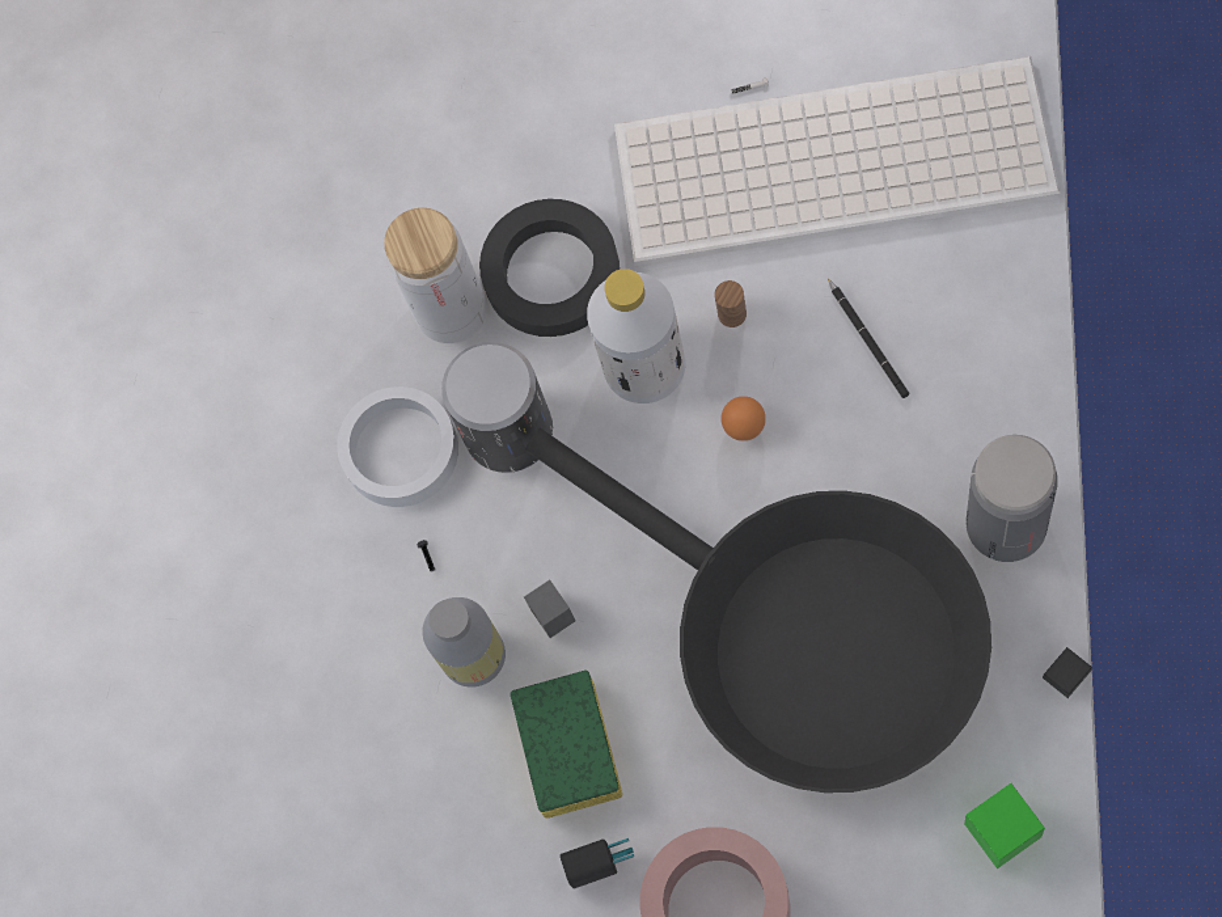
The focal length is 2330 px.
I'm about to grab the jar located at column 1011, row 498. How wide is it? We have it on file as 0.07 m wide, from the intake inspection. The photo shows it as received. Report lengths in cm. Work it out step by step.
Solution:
Actual size ≈ 7.0 cm (from the question)
There's nothing to calculate: the width is 7.0 cm.
